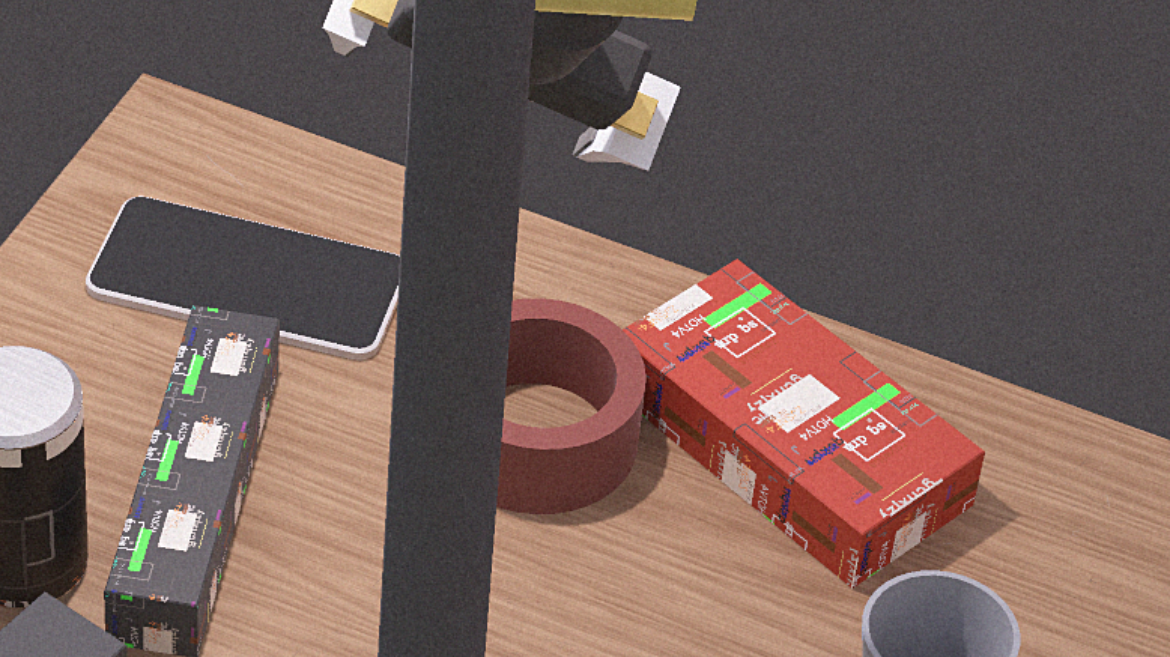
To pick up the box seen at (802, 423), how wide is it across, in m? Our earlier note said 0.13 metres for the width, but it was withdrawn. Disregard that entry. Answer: About 0.1 m
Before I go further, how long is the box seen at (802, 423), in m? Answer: About 0.18 m
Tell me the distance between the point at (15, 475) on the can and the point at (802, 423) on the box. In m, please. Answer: About 0.4 m
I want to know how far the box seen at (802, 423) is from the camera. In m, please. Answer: About 1.83 m
